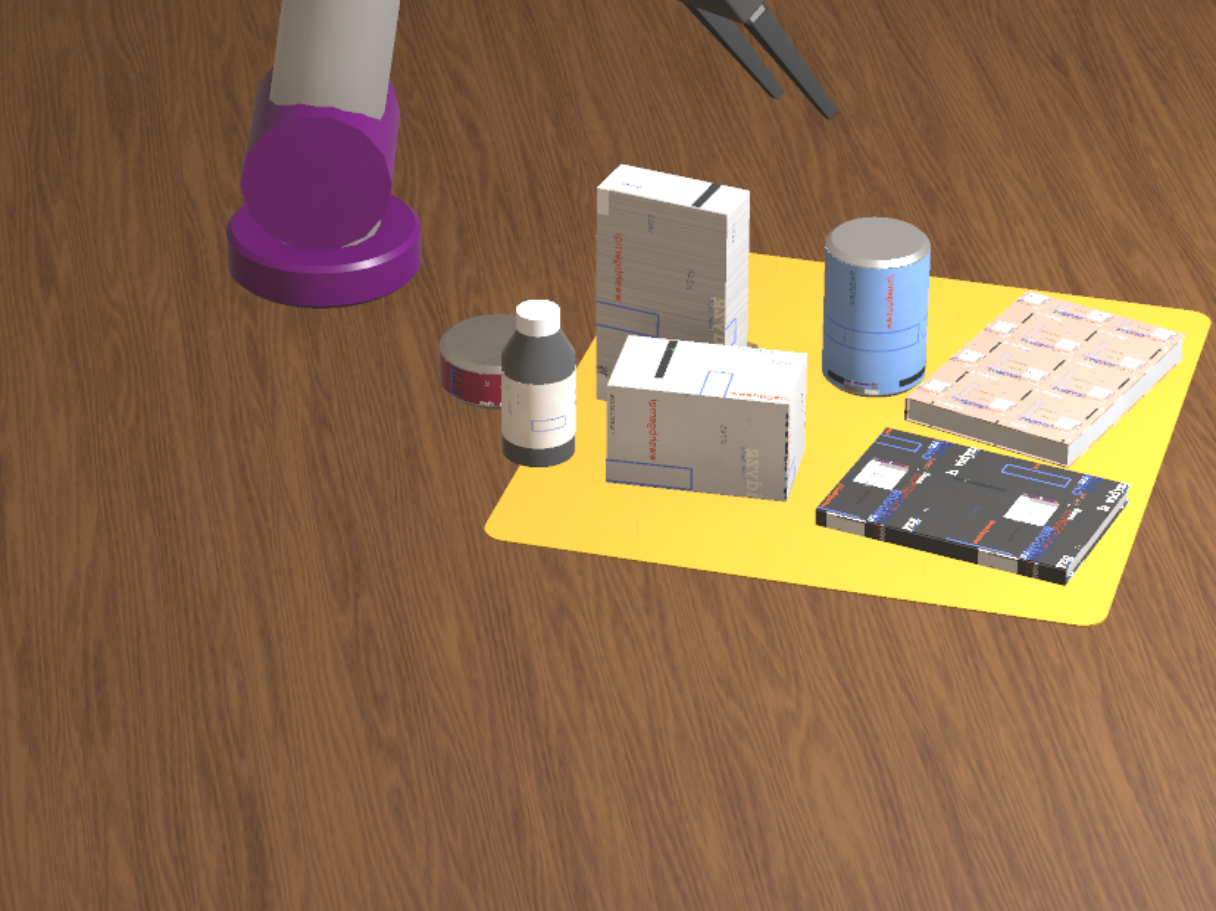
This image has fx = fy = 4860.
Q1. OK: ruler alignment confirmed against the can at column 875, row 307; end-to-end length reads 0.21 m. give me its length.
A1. 0.21 m.

